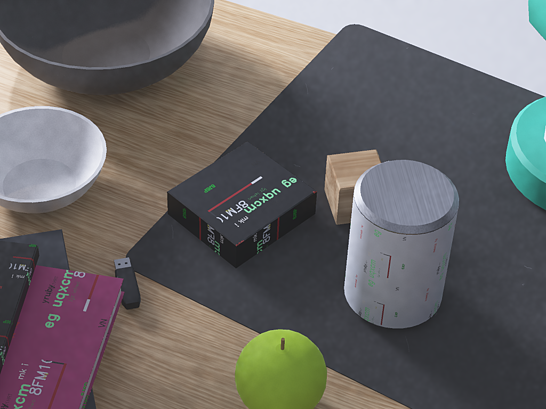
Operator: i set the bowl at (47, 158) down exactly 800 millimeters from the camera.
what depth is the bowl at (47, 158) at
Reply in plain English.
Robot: It's 800 millimeters away.
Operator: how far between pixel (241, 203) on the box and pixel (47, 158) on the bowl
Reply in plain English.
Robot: Straight line: 128 millimeters.
